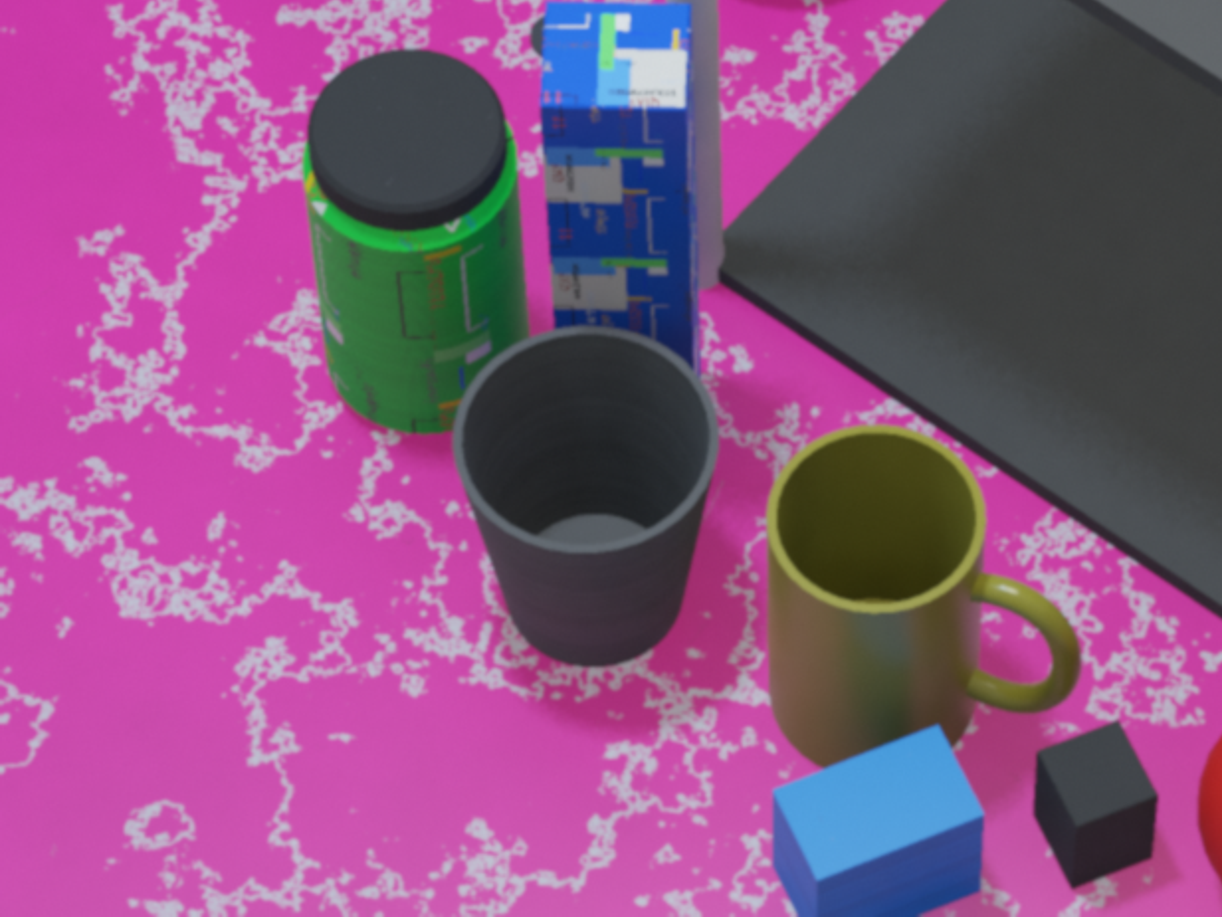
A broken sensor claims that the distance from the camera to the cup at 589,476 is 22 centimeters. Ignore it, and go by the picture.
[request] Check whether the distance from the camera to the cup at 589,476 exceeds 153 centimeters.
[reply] yes
